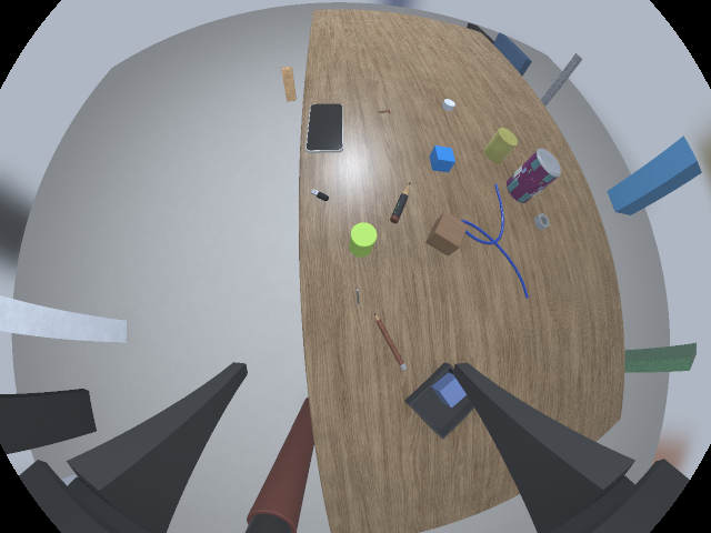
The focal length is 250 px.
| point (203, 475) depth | 0.858 meters. |
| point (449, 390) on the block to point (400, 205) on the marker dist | 0.3 meters. |
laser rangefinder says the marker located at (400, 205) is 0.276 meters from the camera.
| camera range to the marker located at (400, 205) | 0.276 meters. |
